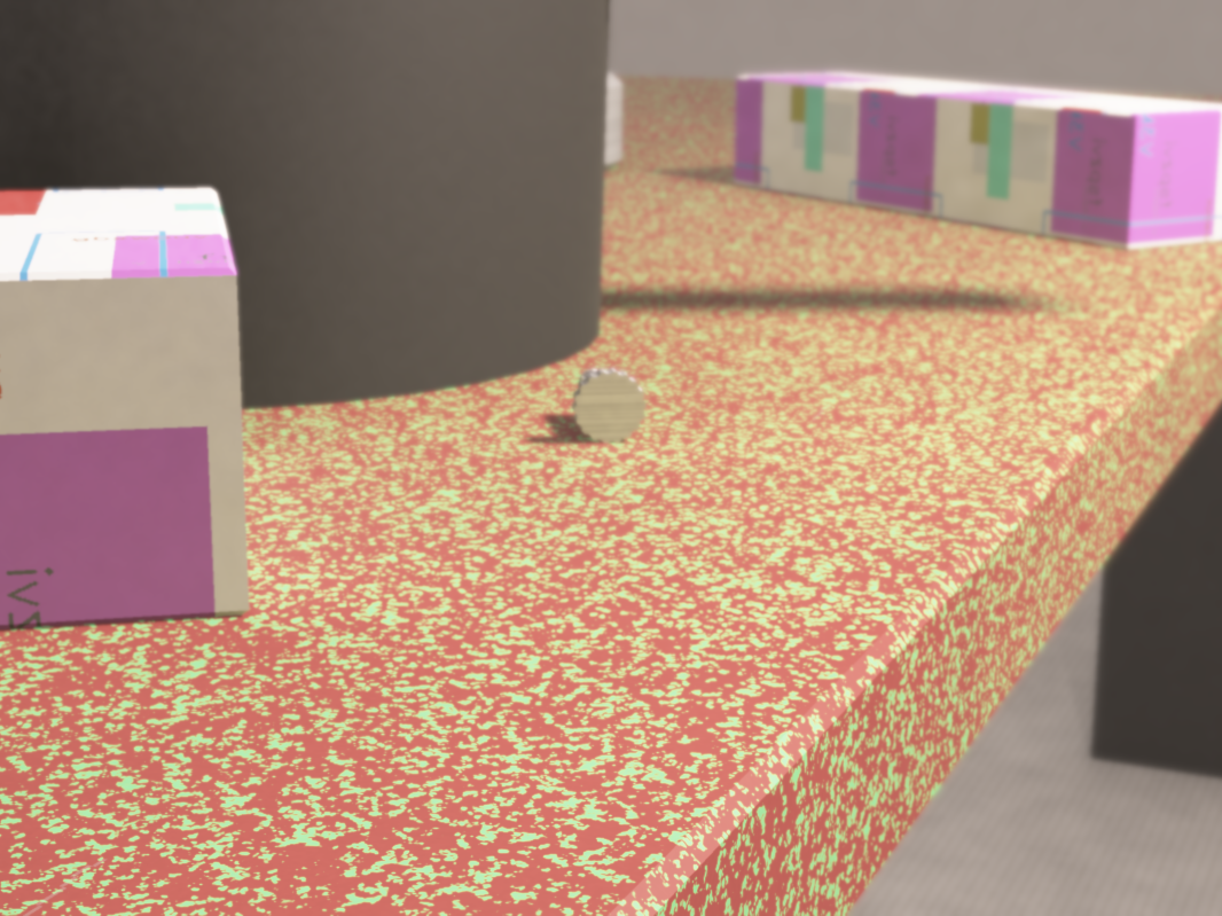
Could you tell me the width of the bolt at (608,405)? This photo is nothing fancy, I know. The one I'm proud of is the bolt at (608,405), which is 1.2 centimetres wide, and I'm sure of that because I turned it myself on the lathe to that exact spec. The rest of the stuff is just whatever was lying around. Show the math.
Real size ≈ 1.2 cm (given)
So the width is 1.2 cm.
